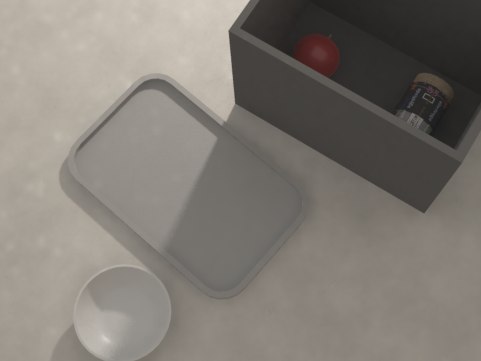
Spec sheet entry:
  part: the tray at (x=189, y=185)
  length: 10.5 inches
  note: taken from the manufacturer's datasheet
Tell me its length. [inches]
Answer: 10.5
